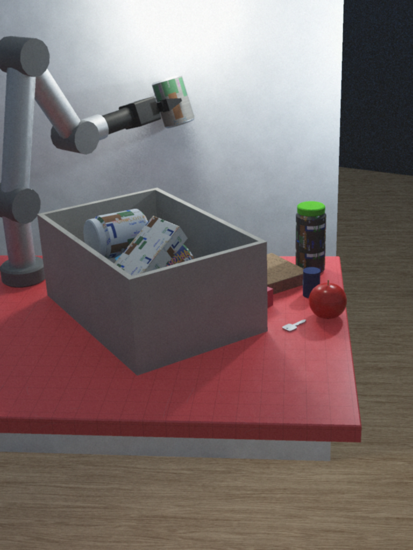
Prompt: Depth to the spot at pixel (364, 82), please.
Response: About 4.74 m

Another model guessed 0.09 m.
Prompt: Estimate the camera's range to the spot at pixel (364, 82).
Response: About 4.74 m

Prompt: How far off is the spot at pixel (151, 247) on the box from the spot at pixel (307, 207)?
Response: About 0.4 m

